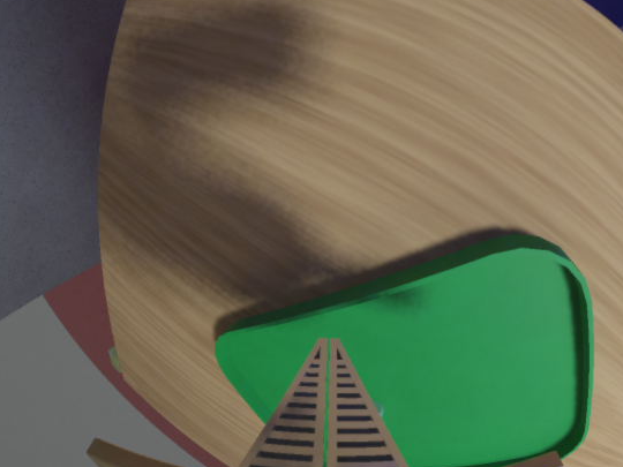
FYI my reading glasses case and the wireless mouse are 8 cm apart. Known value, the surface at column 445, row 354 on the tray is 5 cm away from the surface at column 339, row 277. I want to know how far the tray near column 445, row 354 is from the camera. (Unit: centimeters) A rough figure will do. 10 cm
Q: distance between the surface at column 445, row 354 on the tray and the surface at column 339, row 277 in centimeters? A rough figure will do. 5 cm
